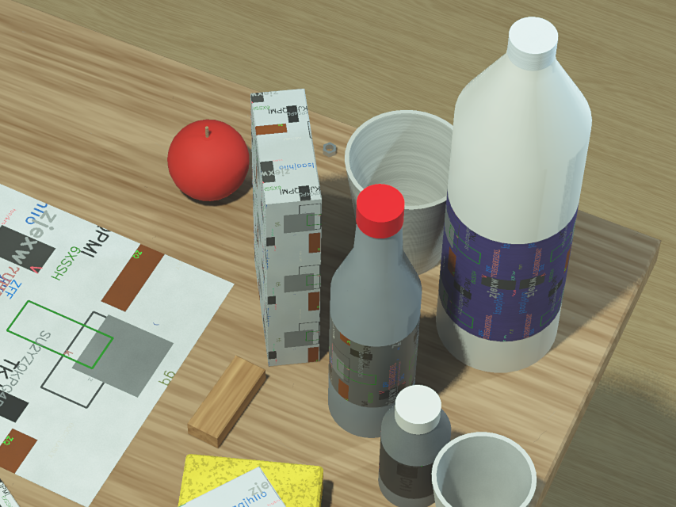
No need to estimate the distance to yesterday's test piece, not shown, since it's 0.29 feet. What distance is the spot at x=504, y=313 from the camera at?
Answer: roughly 5.1 feet
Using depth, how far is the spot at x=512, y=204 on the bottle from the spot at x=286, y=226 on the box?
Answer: roughly 0.5 feet
